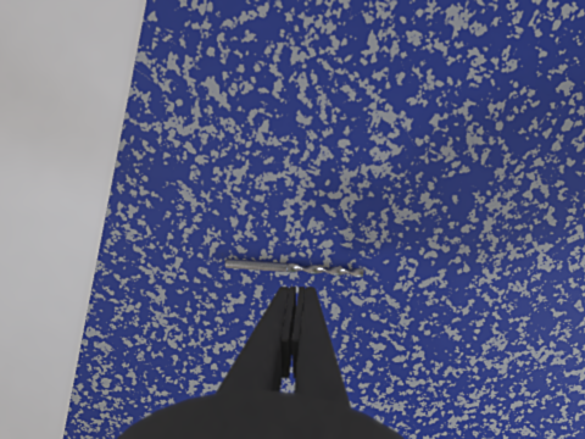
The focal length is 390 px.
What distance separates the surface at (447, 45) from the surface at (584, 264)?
about 12 cm
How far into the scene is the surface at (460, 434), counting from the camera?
about 21 cm
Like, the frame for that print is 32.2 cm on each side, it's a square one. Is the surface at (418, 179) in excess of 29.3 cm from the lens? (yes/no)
no
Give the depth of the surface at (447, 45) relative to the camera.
about 15 cm
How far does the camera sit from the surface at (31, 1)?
about 15.8 cm
